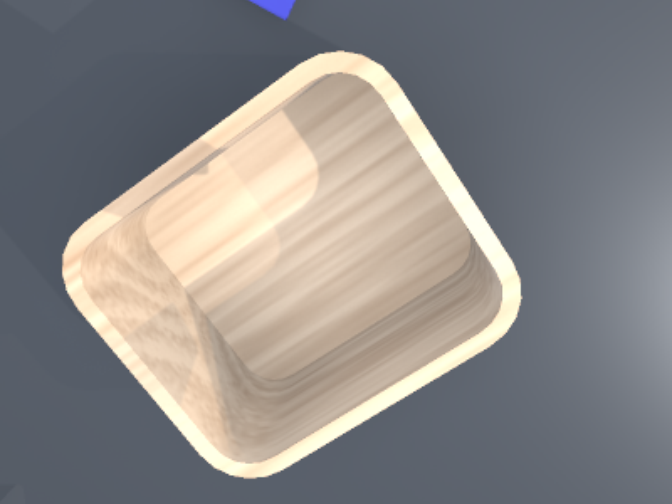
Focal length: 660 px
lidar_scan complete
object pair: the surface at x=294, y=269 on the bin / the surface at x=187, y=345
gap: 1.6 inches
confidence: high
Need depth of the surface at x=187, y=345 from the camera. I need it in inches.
Approx. 7.4 inches.

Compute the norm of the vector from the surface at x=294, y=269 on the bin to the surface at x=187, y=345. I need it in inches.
1.6 inches.

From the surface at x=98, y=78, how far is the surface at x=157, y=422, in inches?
Approx. 4.5 inches.

